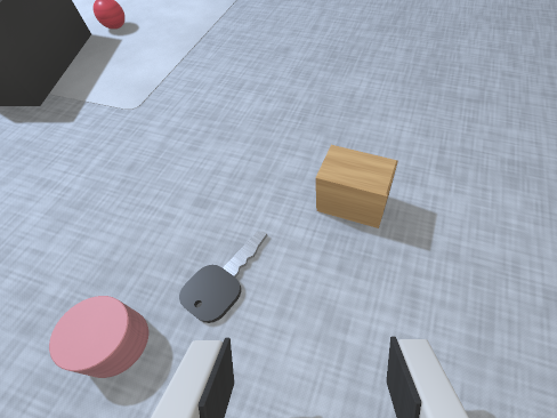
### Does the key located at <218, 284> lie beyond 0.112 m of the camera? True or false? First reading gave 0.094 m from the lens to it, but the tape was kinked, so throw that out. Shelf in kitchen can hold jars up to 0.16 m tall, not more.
true

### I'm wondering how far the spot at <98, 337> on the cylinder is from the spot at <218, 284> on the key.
0.056 m

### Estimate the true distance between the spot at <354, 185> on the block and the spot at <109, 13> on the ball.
0.316 m

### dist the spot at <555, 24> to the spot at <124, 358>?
0.454 m

